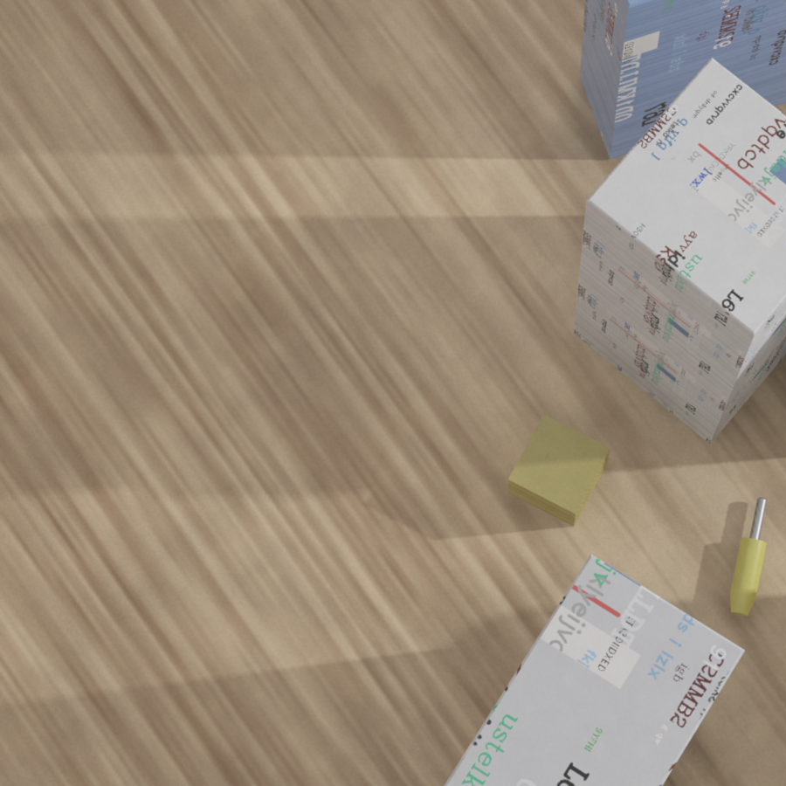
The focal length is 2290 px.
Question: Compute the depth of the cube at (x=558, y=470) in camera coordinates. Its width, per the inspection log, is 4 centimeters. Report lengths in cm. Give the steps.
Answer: True size ≈ 4.0 cm (your figure)
Edge pixels: (523, 451), (593, 488)
Size in pixels = √((593 − 523)² + (488 − 451)²) = 79 px
Distance from the camera = focal length × true size ÷ size in pixels = 2290 × 4.0 ÷ 79 = 115.9 cm
